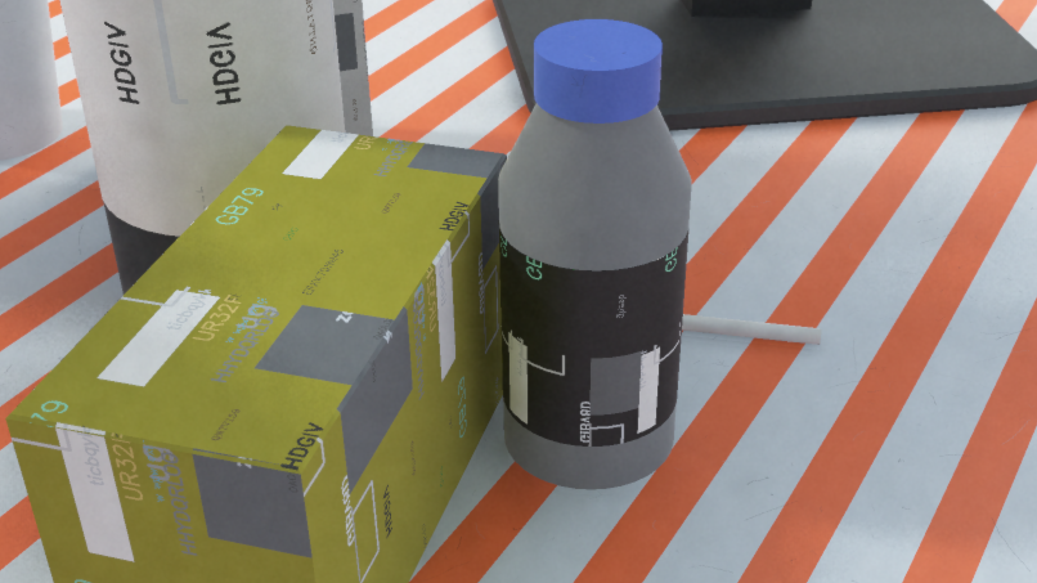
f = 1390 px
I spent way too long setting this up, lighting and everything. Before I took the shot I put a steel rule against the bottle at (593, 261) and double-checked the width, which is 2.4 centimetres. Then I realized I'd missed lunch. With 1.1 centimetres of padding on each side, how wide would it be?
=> 4.6 centimetres
